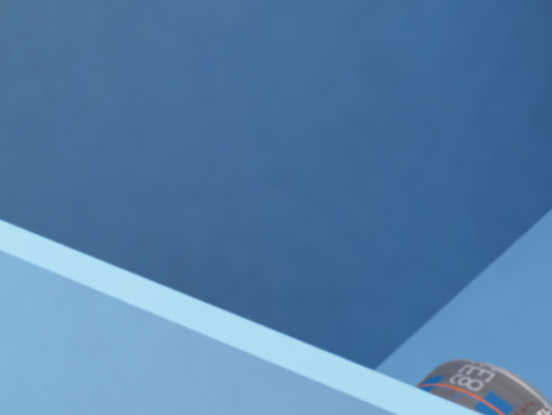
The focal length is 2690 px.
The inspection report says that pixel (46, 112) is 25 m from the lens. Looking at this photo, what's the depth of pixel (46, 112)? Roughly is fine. About 25 inches, going by the photo. Is 25 m a typo?
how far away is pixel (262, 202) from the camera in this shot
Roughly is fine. 28 inches.
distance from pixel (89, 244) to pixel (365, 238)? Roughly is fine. 4 inches.
